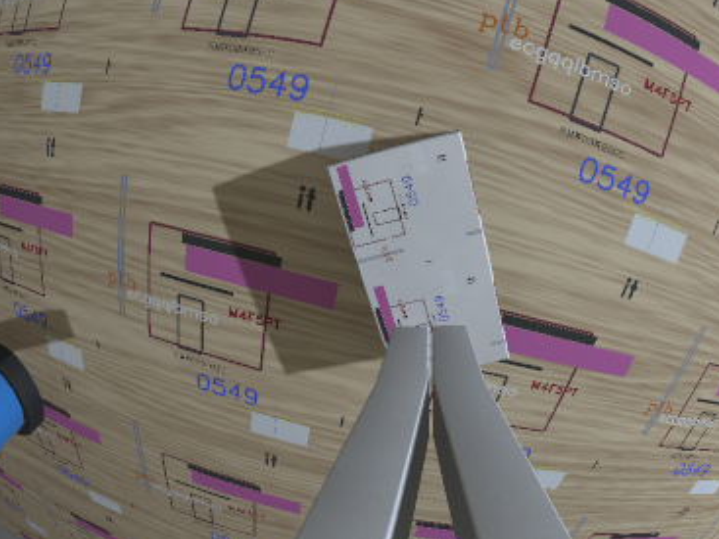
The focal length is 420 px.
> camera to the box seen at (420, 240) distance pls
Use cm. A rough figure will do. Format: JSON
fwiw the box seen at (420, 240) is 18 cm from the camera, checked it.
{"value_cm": 18}
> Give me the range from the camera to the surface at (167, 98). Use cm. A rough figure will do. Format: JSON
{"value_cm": 20}
